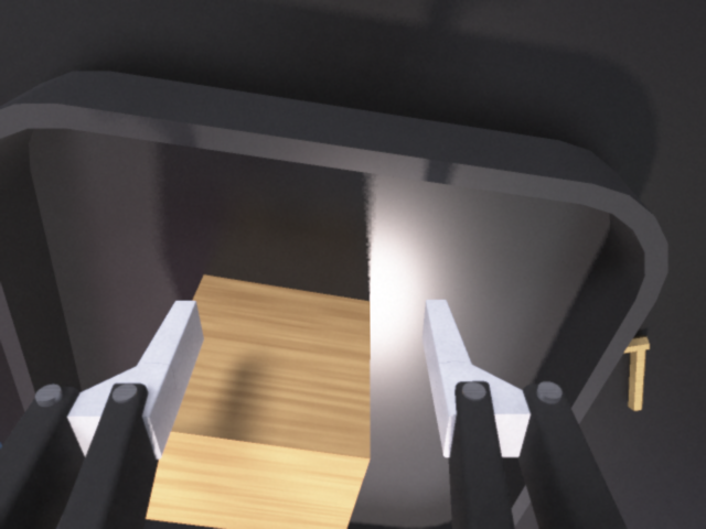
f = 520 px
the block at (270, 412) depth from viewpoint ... 15.2 cm
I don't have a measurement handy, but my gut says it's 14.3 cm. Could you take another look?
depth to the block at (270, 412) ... 15.2 cm
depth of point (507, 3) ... 14.4 cm
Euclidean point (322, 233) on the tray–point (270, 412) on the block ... 6.5 cm
